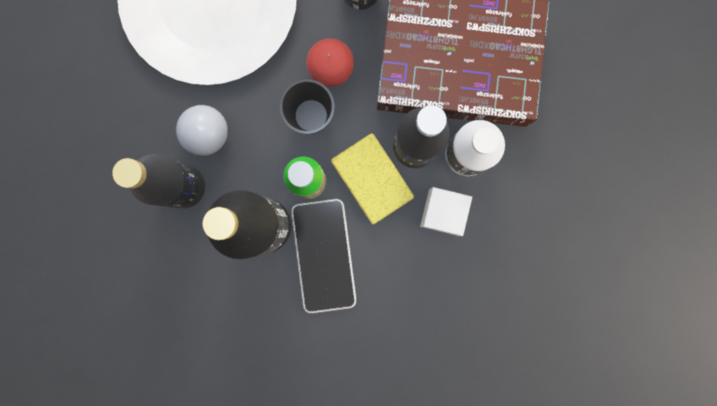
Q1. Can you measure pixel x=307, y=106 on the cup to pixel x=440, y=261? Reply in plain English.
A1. I'd say 27.9 centimetres.

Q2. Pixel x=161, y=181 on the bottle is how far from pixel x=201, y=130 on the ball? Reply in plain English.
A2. roughly 12.9 centimetres

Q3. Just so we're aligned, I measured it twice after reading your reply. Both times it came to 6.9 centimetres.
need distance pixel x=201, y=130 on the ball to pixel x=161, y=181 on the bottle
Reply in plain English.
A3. 6.9 centimetres, as you mentioned.

